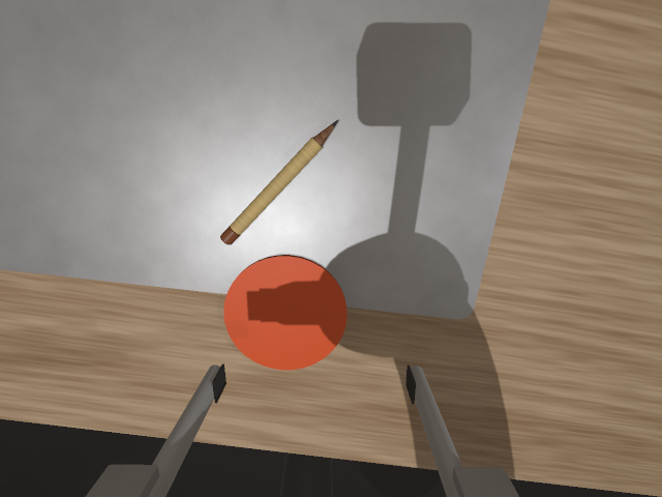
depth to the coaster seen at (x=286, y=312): 24.4 centimeters
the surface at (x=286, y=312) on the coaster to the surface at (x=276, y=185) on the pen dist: 9.6 centimeters
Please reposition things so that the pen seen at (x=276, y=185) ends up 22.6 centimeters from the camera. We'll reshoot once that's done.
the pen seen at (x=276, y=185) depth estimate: 21.6 centimeters
